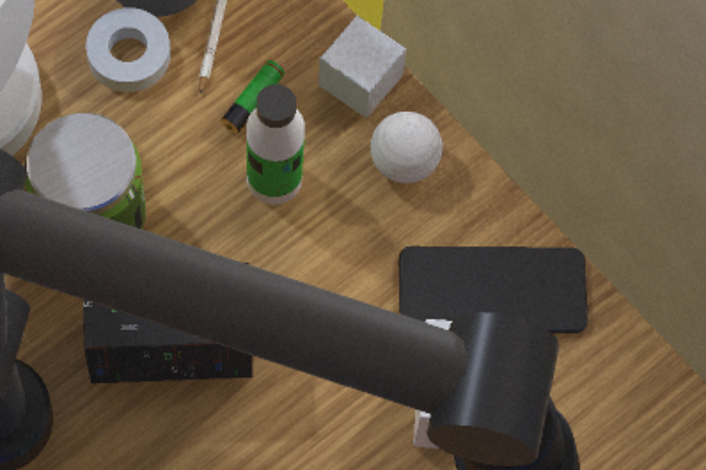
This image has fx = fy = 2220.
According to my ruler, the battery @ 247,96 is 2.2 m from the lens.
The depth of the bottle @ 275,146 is 2.1 m.
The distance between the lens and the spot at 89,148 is 2.1 m.
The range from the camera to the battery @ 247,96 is 2.2 m.
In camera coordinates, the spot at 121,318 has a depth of 2 m.
